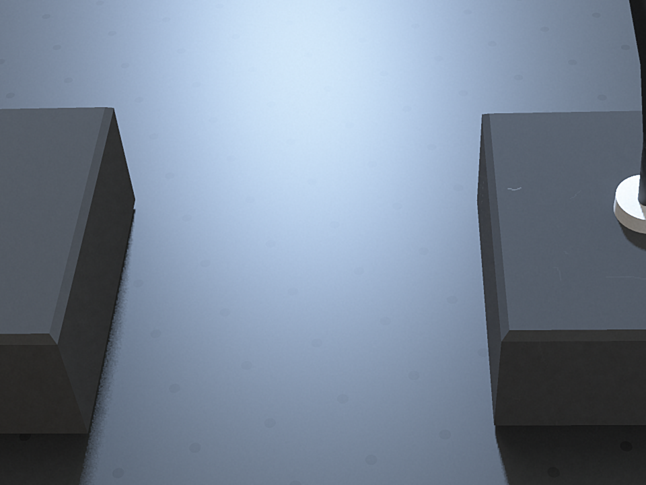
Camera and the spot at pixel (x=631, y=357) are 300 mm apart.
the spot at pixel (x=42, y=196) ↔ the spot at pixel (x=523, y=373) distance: 142 mm.
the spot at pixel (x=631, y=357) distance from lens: 300 mm.
